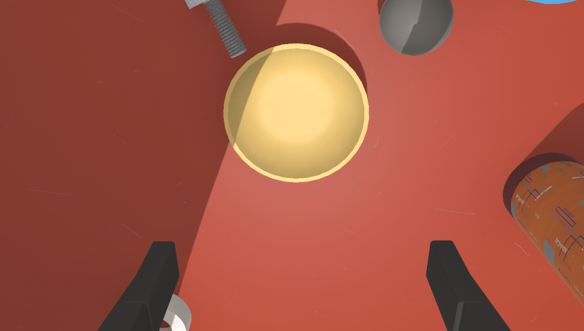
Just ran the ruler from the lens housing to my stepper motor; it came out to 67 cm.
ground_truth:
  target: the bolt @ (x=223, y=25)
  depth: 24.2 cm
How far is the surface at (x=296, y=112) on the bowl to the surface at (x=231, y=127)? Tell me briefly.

4.1 cm

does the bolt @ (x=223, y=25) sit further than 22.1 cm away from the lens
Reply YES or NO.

YES

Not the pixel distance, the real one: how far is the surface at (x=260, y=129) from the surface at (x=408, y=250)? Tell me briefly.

13.8 cm

